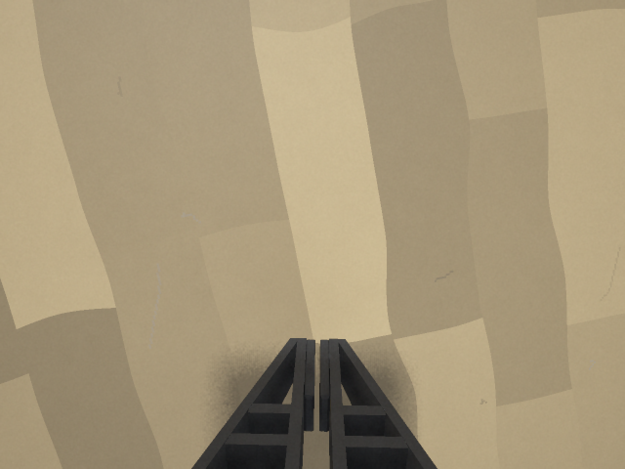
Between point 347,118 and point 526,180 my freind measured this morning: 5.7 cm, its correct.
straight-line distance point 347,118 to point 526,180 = 5.7 cm
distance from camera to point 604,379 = 13.6 cm
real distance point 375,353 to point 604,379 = 7.8 cm
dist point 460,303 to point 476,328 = 1 cm
